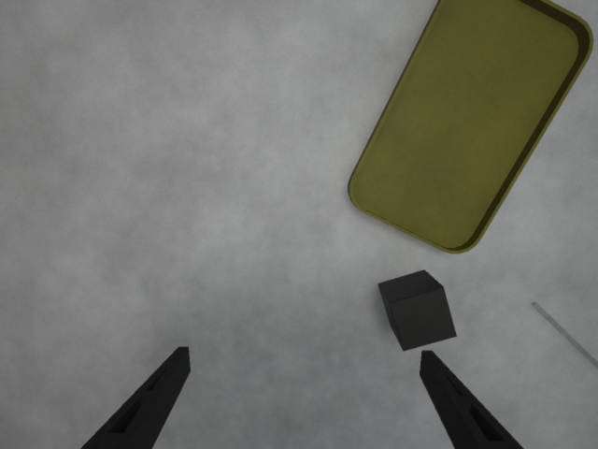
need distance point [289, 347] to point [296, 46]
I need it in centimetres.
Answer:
20 cm
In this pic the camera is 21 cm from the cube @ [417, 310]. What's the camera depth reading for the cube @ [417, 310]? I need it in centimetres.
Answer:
21 cm
